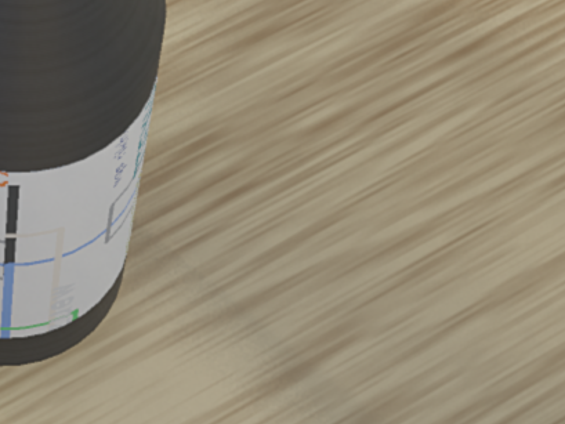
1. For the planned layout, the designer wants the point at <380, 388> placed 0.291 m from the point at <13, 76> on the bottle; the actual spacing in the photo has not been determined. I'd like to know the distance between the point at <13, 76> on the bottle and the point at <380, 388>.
0.136 m
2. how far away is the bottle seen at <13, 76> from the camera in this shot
0.346 m
